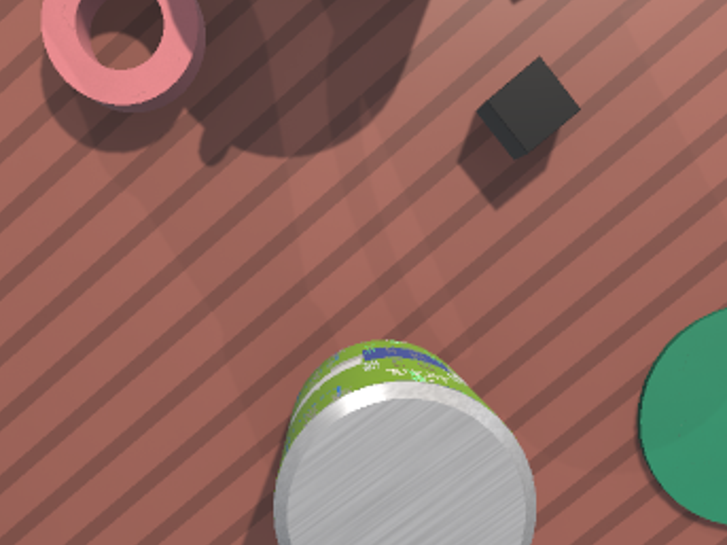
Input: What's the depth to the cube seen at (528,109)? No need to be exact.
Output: 31 cm
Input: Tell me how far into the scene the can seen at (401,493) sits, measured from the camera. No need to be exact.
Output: 23 cm
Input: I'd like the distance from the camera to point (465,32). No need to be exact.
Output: 34 cm
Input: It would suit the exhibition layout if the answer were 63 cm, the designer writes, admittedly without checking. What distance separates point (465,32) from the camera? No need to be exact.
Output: 34 cm
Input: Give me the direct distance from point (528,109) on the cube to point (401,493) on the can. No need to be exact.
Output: 15 cm
